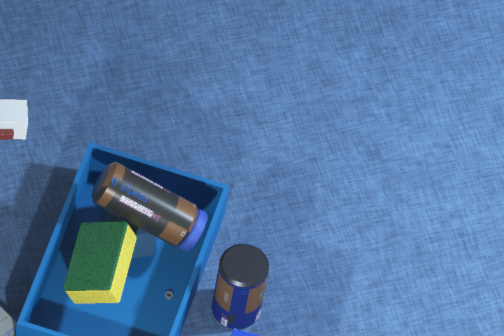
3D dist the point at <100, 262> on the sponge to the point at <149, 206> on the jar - 0.3 ft
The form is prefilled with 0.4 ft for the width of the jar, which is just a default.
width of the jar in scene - 0.2 ft
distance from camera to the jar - 13.4 ft
